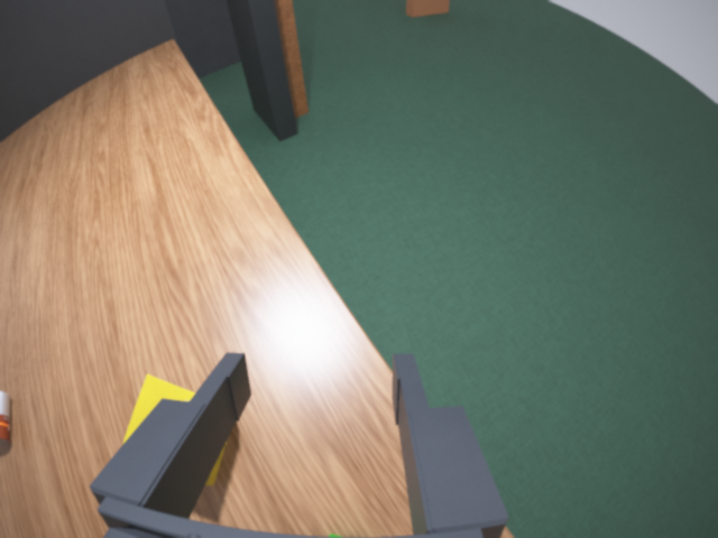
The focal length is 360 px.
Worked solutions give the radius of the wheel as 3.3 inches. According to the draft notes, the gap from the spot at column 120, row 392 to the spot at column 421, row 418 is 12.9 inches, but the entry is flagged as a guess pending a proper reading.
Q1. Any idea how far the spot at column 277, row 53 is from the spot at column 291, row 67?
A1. around 8.5 inches

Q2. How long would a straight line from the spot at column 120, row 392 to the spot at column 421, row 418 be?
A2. around 13.4 inches

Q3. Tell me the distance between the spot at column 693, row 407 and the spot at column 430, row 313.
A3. around 40.5 inches

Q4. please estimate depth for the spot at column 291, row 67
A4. around 53.5 inches

